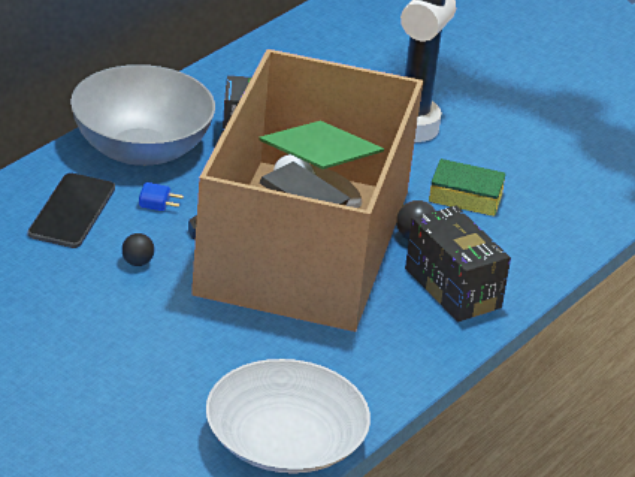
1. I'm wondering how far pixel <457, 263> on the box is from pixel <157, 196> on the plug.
Somewhere around 40 cm.
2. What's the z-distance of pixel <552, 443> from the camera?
Its depth is about 361 cm.
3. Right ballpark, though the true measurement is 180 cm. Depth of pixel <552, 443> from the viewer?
It's 180 cm away.
